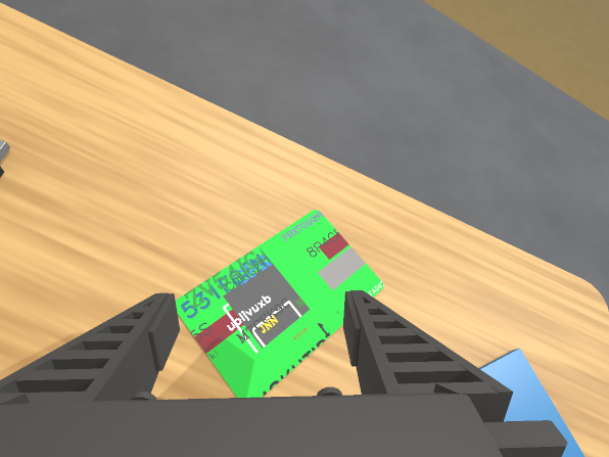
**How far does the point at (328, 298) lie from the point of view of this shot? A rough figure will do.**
17 centimeters

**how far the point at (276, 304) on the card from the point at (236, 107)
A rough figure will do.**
12 centimeters

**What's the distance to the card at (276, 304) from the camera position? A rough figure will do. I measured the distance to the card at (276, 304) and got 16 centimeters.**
16 centimeters

